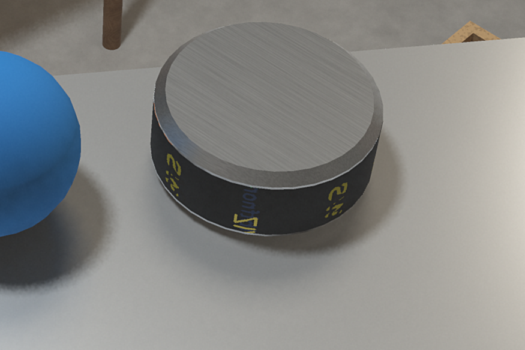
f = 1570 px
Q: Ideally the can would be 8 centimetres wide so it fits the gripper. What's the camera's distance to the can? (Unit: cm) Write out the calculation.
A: Physical size ≈ 8.2 cm
Edge pixels: (152, 116), (378, 141)
Size in the image = √((378 − 152)² + (141 − 116)²) = 227 px
Depth = focal length × physical size / size in the image = 1570 × 8.2 / 227 = 56.7 cm
